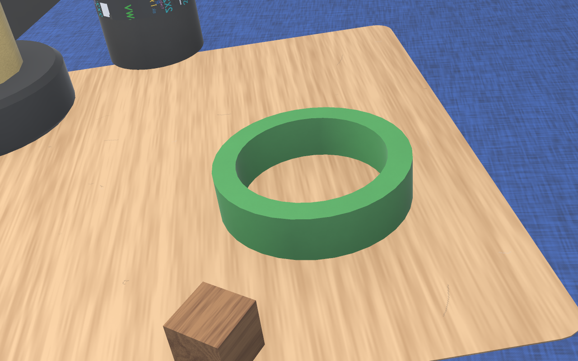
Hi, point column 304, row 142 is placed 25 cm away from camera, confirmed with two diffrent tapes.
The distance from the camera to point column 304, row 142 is 25 cm.
